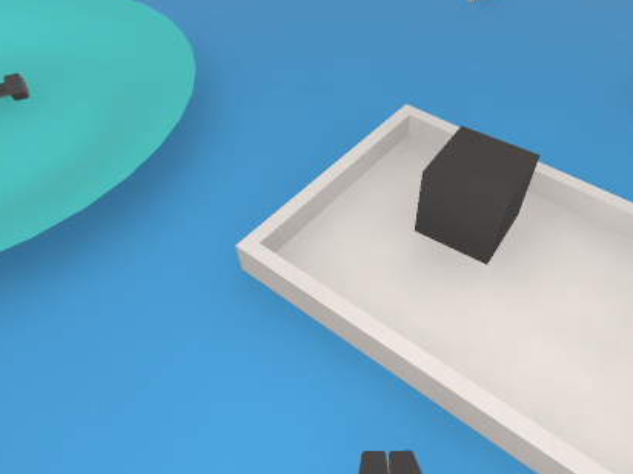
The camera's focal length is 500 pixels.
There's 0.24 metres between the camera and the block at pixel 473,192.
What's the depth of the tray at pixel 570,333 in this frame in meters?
0.236
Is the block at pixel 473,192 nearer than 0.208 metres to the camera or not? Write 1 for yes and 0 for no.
0
